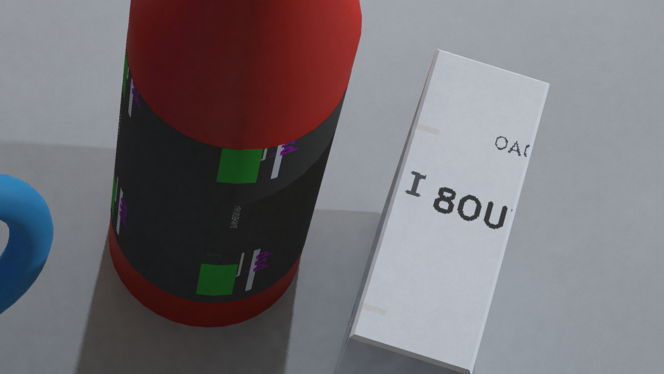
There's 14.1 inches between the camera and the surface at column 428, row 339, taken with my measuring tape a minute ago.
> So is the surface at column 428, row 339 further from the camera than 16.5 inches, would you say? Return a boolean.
False
